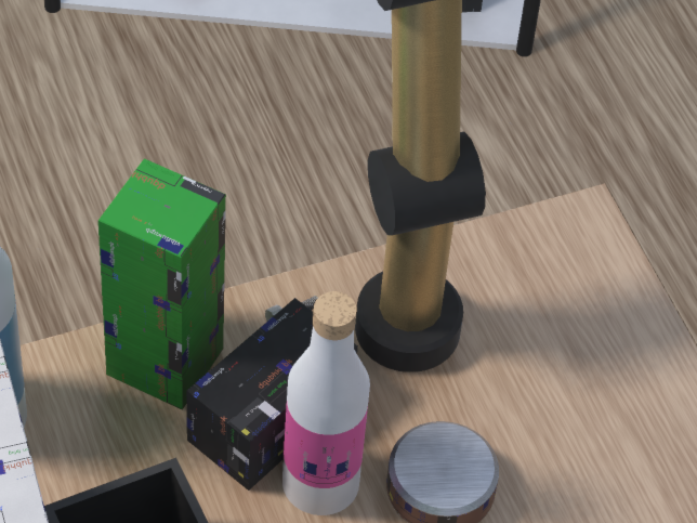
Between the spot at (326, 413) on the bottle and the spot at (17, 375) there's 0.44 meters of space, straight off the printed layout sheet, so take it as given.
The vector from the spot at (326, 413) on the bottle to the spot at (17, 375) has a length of 0.44 meters.
